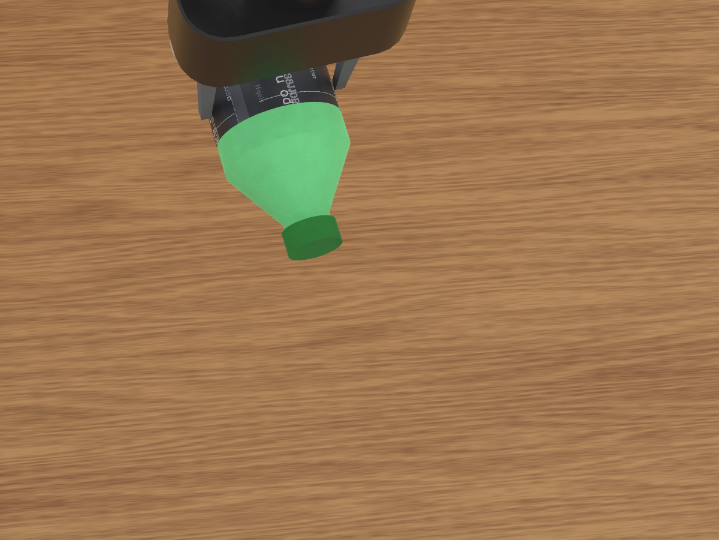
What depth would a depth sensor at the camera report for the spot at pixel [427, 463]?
Its depth is about 182.2cm.
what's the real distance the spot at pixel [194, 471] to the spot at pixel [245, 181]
About 81.5cm apart.
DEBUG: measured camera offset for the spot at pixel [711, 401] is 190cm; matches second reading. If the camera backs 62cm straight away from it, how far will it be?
It works out to 252cm.
